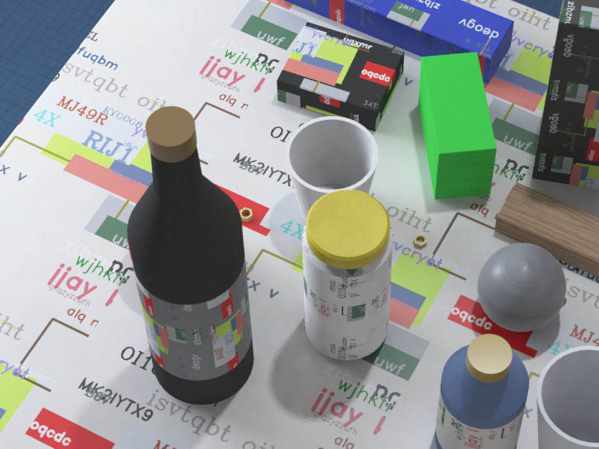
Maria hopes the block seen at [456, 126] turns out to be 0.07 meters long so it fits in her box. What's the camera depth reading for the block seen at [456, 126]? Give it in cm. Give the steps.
Actual size ≈ 11.4 cm
Edge pixels: (444, 55), (469, 195)
Size in pixels = √((469 - 444)² + (195 - 55)²) = 142 px
Focal length ≈ 1690 px
Depth = focal length × actual size / size in pixels = 1690 × 11.4 / 142 = 135.7 cm
